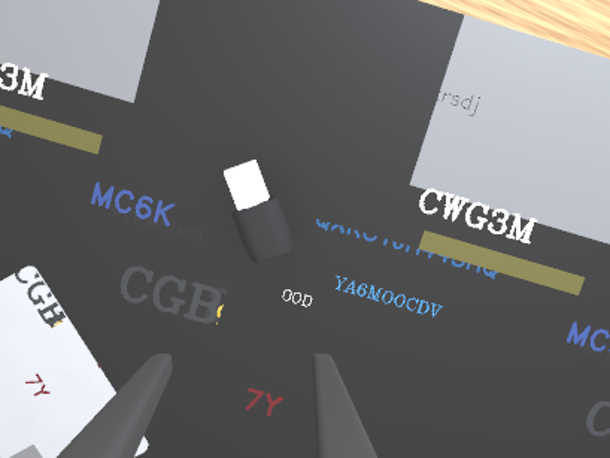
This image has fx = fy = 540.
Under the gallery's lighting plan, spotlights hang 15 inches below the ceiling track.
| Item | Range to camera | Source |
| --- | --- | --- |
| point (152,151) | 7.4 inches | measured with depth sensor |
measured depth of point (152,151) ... 7.4 inches
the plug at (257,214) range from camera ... 7.1 inches
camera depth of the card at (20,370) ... 8.1 inches
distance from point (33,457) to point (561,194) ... 8.6 inches
